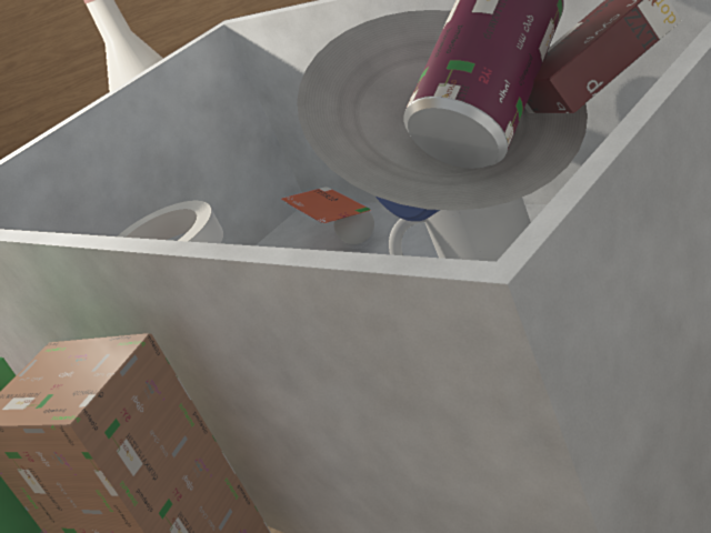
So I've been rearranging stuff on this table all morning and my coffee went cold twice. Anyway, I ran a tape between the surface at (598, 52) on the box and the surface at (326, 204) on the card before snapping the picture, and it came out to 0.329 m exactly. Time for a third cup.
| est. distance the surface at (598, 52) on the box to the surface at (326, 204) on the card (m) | 0.329 |
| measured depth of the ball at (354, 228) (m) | 0.726 |
